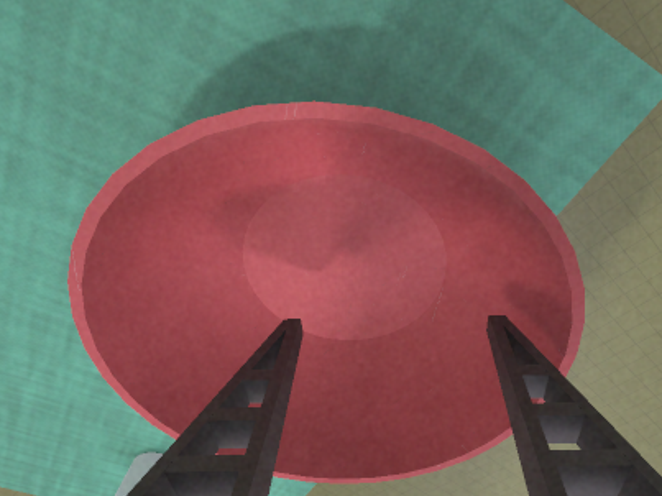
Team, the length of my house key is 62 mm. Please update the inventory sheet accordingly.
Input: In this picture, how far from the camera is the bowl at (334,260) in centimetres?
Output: 13.7 centimetres
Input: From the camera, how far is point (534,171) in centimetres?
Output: 11.4 centimetres
